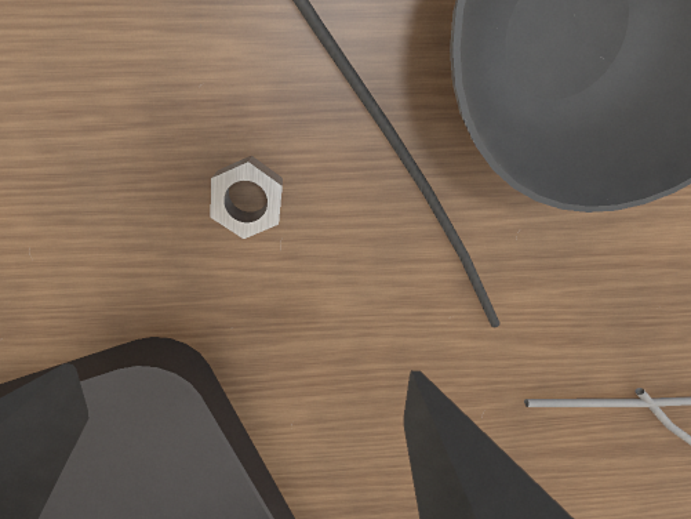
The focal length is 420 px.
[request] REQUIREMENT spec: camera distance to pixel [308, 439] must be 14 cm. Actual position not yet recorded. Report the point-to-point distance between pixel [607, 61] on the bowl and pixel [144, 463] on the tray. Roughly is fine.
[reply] 42 cm.
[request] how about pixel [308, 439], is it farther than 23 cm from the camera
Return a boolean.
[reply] True
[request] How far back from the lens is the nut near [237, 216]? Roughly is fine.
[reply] 24 cm.
